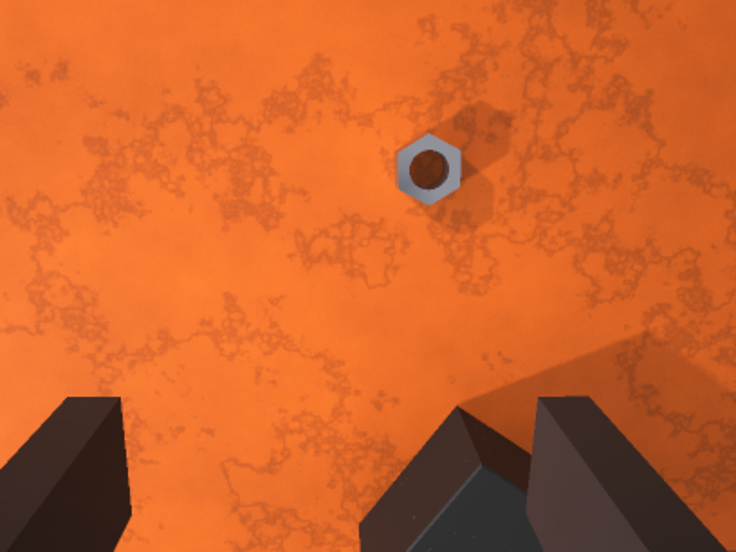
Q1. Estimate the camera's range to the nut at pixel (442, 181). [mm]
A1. 231 mm

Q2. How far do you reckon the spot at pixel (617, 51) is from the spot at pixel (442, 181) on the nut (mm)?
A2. 90 mm

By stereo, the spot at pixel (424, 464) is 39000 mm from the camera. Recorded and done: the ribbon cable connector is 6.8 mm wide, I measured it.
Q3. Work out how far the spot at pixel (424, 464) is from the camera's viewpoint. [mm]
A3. 39000 mm can't be right. It looks like about 264 mm.

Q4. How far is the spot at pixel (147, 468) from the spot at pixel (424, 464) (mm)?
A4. 135 mm

